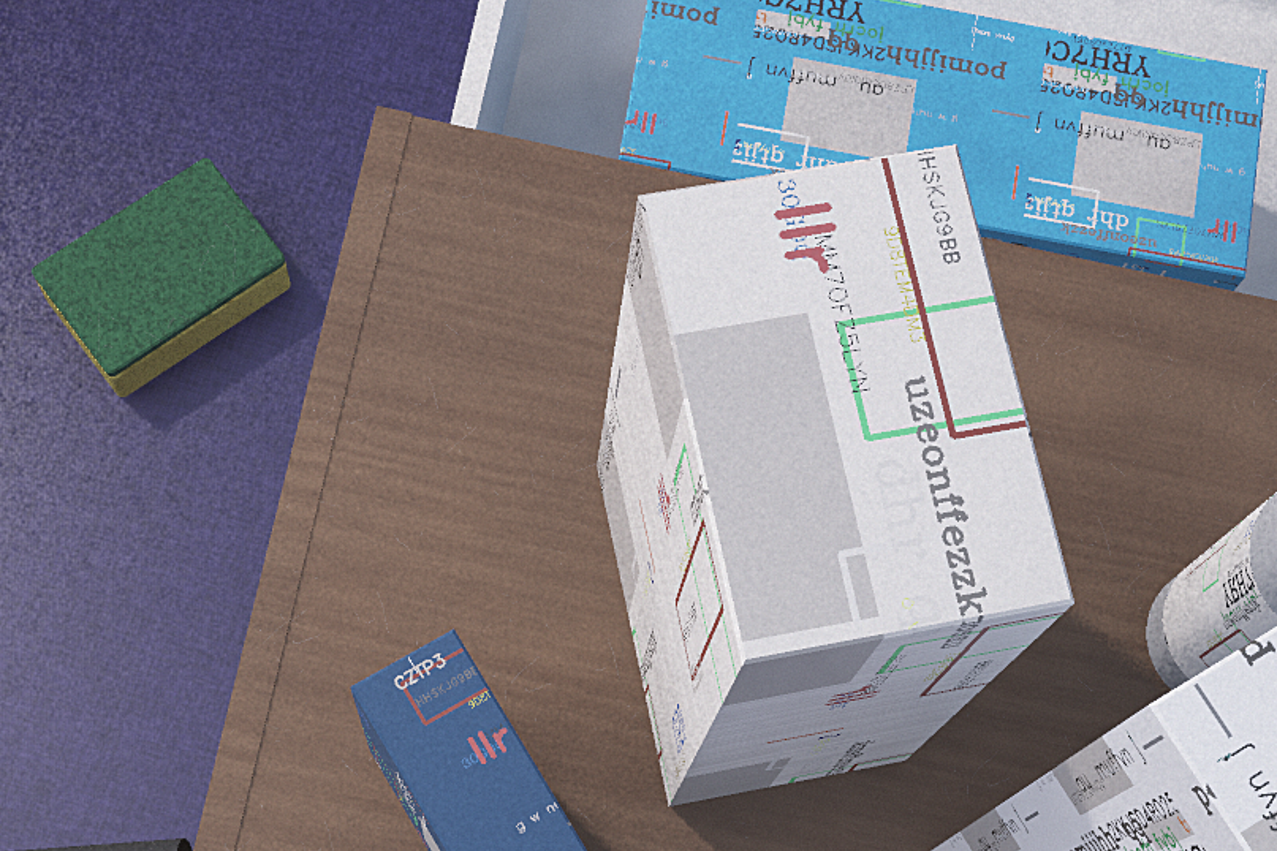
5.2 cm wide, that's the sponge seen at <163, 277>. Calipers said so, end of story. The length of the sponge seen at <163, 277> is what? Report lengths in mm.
74 millimetres
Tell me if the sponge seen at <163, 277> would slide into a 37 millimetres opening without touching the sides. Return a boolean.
false
